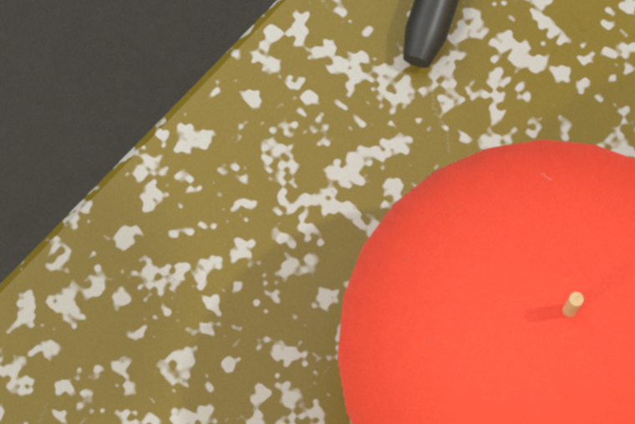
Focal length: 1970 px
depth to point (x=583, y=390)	35.5 cm.
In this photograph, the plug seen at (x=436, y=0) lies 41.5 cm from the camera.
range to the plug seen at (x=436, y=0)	41.5 cm.
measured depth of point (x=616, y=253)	33.9 cm.
